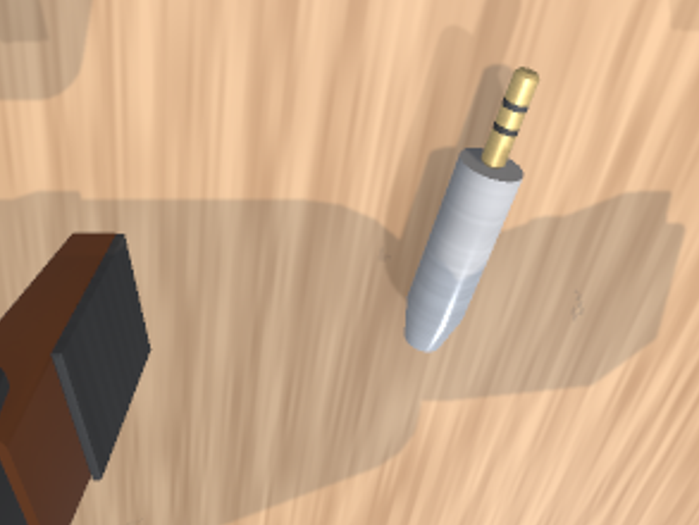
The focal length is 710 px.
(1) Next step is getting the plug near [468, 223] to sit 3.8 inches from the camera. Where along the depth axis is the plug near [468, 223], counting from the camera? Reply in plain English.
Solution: Along the camera's viewing axis, the plug near [468, 223] is 3.9 inches out.
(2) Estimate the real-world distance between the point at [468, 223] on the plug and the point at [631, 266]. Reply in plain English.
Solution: The segment joining the point at [468, 223] on the plug and the point at [631, 266] has a length of 1.3 inches.
